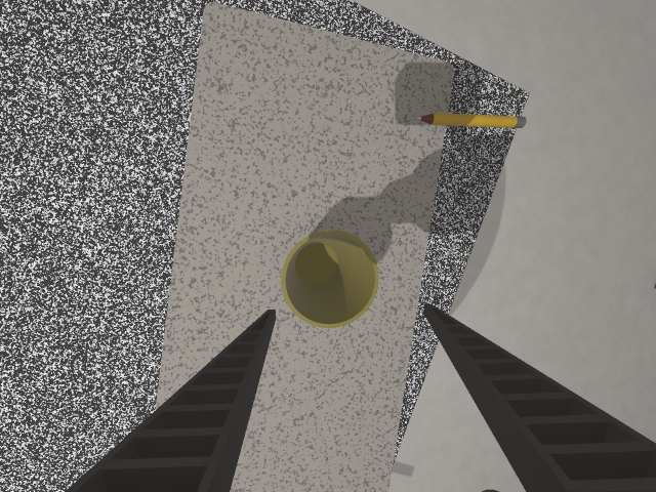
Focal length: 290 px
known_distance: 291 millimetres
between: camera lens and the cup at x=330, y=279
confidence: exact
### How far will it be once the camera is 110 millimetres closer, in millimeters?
181

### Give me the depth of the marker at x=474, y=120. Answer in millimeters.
296

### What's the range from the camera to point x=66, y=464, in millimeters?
269

